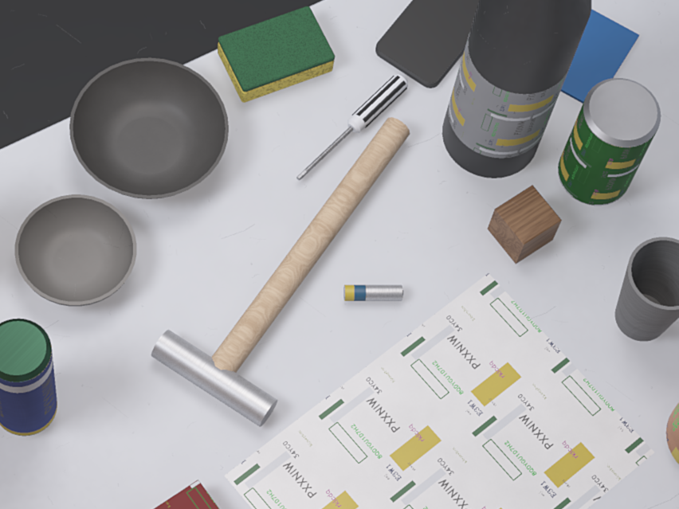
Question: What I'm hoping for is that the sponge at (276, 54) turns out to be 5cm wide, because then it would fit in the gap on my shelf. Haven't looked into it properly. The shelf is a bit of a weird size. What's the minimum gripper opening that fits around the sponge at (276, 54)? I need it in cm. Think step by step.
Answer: Depth ≈ 181.0 cm
Edges: (264, 22), (287, 86)
Size in pixels = sqrt((287 - 264)^2 + (86 - 22)^2) = 68 px
Focal length ≈ 2010 px
True size = depth * size in pixels / focal length = 181.0 * 68 / 2010 = 6.1 cm
